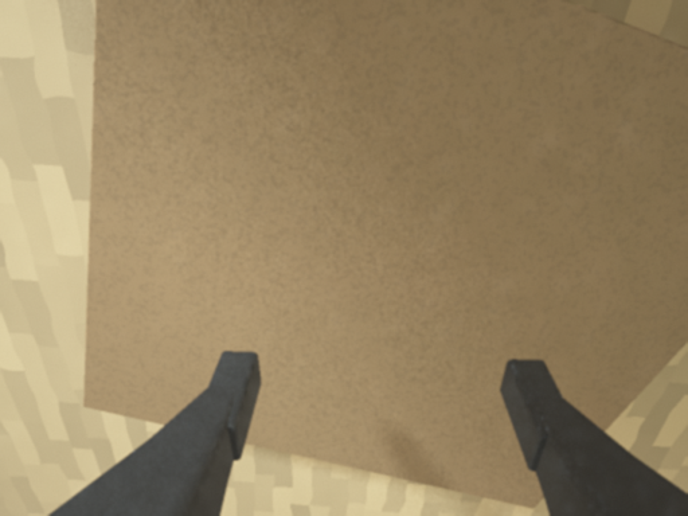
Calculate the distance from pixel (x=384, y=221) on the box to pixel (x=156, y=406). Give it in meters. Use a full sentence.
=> The segment joining pixel (x=384, y=221) on the box and pixel (x=156, y=406) has a length of 0.145 m.
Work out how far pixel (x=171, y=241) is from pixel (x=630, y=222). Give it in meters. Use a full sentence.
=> The direct distance between pixel (x=171, y=241) and pixel (x=630, y=222) works out to 0.17 m.
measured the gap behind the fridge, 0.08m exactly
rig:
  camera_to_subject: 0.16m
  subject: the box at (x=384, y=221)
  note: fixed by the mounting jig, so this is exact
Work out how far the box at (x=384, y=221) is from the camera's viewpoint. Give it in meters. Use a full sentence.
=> The depth of the box at (x=384, y=221) is 0.16 m.
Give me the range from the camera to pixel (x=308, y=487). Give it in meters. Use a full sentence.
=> Pixel (x=308, y=487) has a depth from the camera of 0.311 m.
